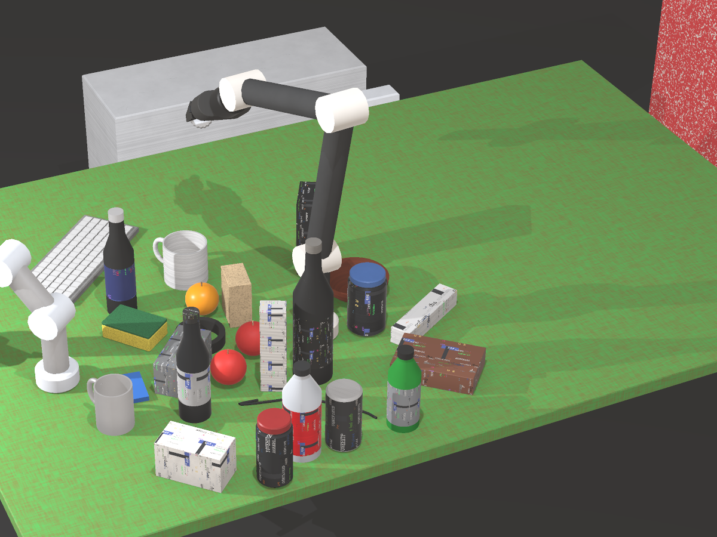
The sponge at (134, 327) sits 3.5 m from the camera.
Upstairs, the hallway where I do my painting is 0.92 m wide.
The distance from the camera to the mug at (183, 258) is 3.6 m.
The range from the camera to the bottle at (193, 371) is 3.2 m.
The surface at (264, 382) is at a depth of 3.3 m.
